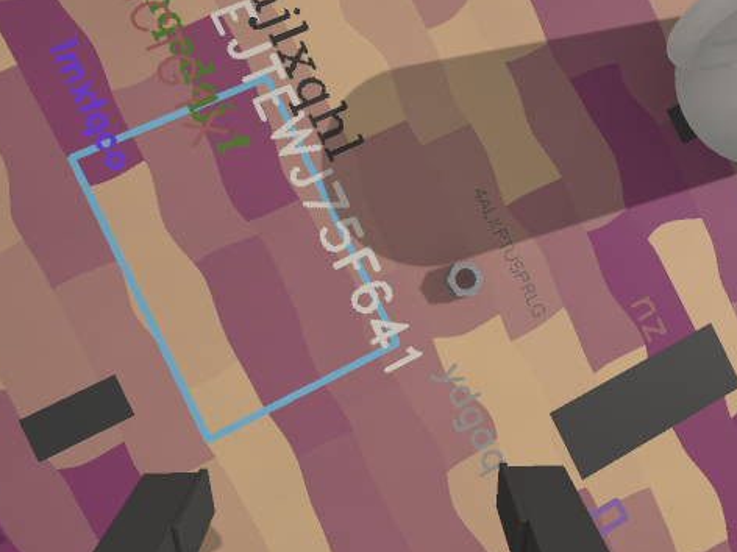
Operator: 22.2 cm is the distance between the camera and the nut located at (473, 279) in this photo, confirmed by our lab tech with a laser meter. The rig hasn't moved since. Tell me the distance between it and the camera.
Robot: 22.2 cm.
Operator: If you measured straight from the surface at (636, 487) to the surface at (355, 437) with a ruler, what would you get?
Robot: Around 14.1 cm.
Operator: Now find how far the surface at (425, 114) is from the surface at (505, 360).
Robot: Around 12.6 cm.
